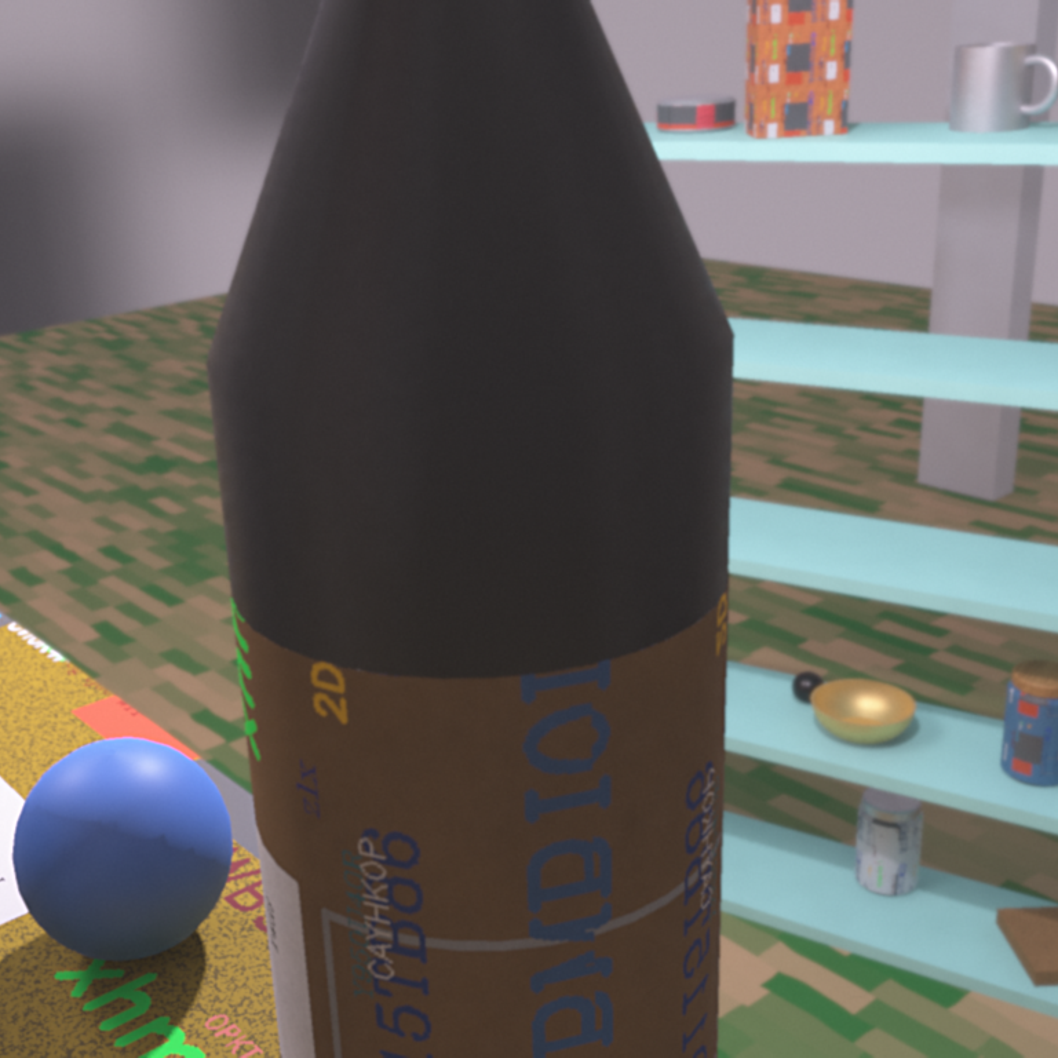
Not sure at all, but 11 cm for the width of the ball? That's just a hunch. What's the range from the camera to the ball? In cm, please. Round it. 35
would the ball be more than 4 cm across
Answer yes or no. Yes.
